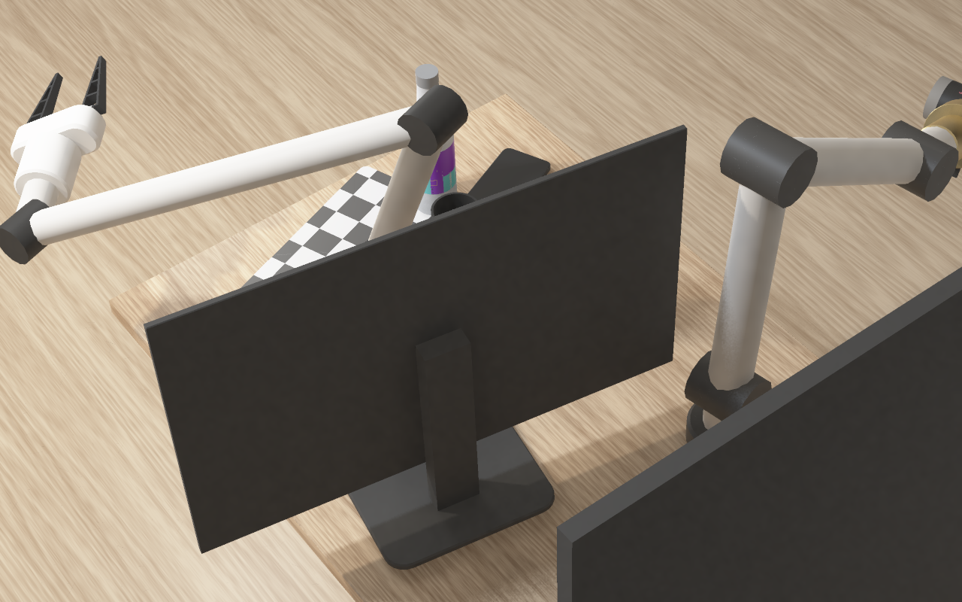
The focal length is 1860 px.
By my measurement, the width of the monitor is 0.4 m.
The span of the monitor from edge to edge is 0.4 m.
